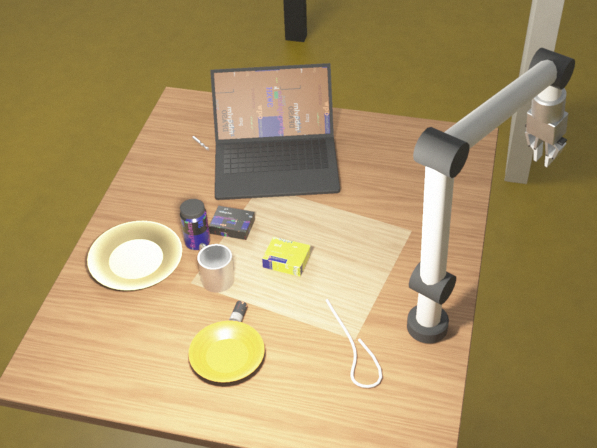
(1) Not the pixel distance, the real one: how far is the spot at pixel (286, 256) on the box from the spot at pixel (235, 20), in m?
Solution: 2.71
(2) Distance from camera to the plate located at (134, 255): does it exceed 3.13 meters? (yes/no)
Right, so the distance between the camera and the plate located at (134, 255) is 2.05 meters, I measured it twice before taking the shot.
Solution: no
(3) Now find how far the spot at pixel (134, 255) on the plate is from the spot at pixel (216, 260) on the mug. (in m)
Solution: 0.2
